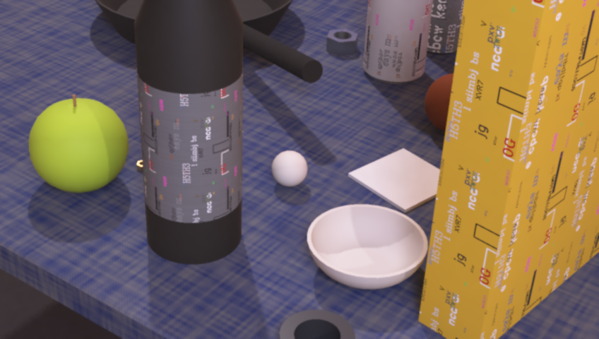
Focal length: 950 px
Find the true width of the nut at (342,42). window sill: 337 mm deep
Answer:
34 mm.
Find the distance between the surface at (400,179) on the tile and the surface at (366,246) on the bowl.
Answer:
105 mm.
